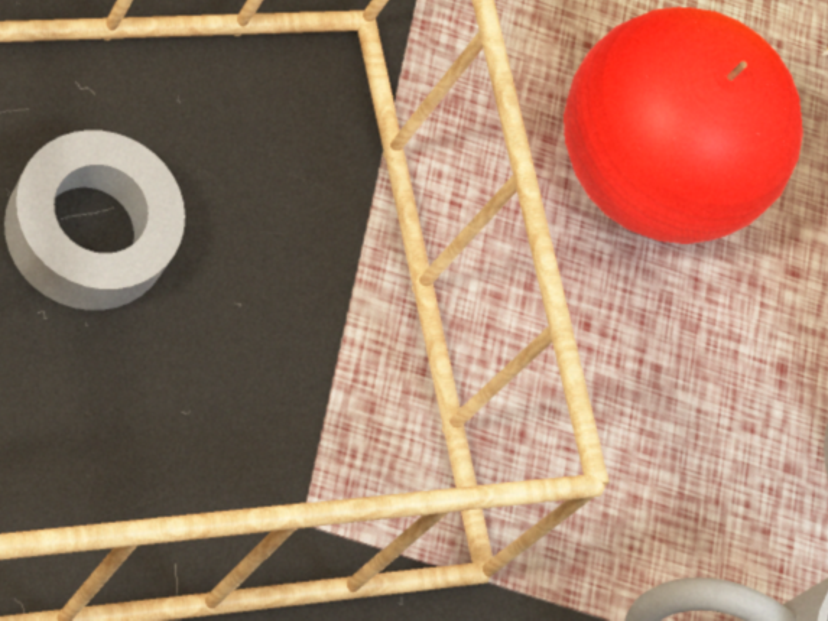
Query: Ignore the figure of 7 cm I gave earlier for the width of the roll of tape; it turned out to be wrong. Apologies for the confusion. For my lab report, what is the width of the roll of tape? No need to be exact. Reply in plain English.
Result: roughly 6 cm
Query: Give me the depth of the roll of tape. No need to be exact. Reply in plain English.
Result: Depth: 86 cm.
